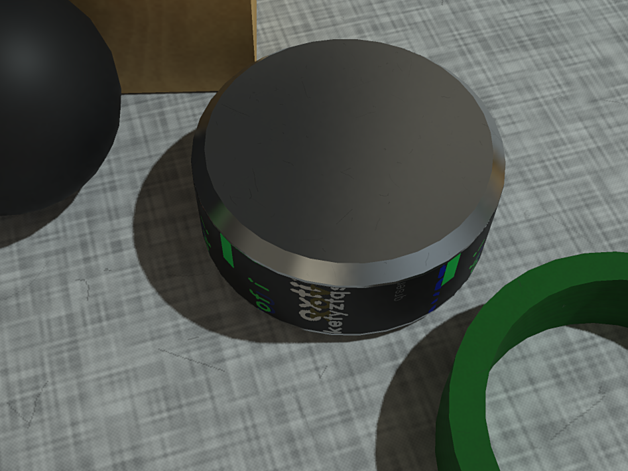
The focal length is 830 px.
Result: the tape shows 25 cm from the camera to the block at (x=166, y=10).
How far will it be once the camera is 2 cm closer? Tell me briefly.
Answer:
That would be 23 cm.
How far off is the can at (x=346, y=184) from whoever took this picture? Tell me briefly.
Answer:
In camera coordinates, the can at (x=346, y=184) has a depth of 21.6 cm.
